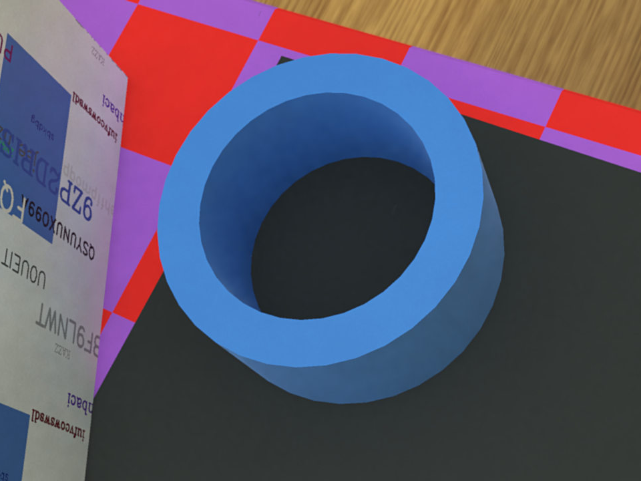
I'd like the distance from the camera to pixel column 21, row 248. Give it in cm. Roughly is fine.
34 cm or so.
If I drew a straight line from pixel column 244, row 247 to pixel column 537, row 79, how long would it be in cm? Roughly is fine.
About 97 cm.
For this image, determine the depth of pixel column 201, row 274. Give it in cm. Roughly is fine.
It's roughly 33 cm from the lens.
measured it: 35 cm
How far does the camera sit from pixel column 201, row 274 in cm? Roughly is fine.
35 cm from the camera.
